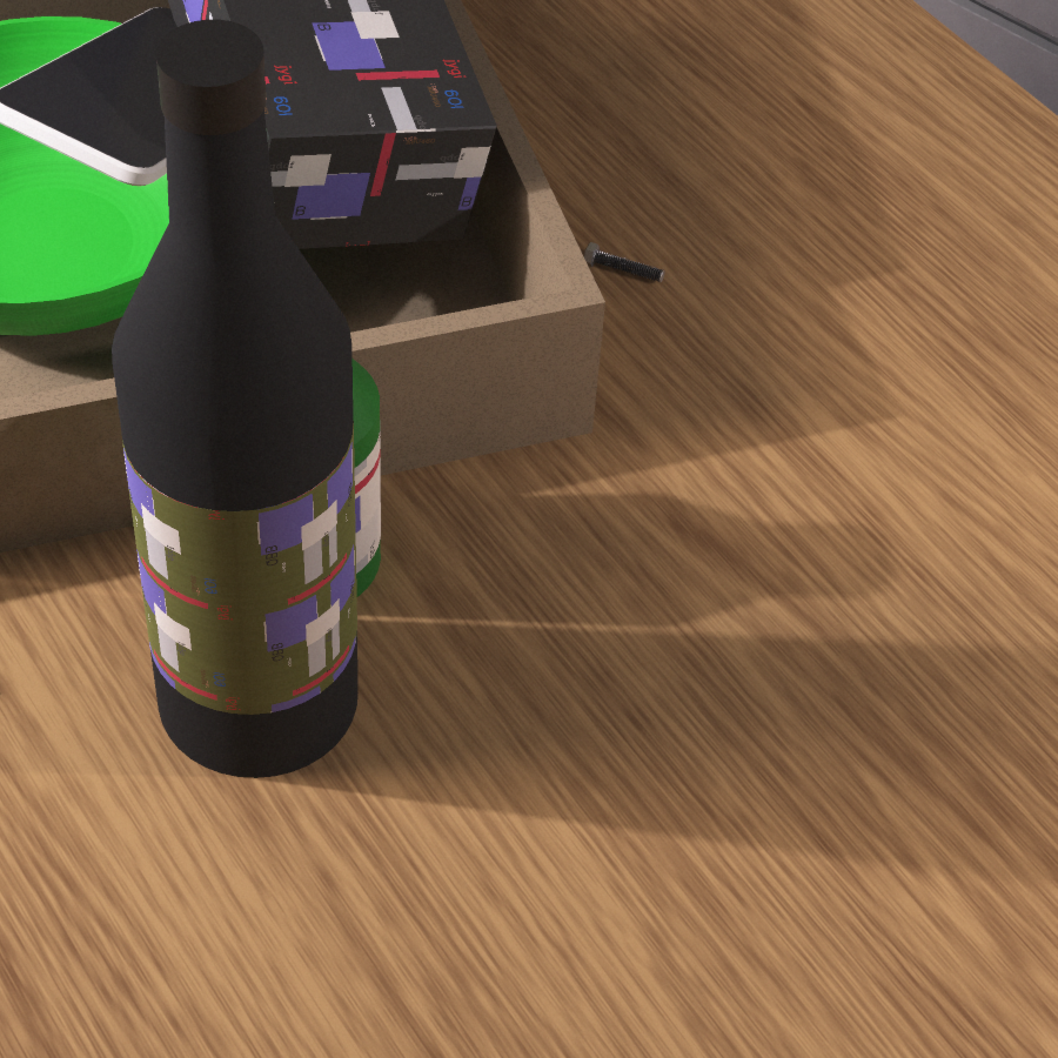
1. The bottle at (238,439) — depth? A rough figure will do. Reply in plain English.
Maybe 70 centimeters.
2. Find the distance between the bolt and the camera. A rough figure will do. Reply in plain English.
Roughly 100 centimeters from the viewpoint.
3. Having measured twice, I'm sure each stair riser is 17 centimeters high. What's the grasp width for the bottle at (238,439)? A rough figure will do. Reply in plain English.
Something like 7 centimeters.
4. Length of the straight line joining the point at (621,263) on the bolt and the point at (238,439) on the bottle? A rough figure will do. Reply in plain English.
Straight line: 35 centimeters.
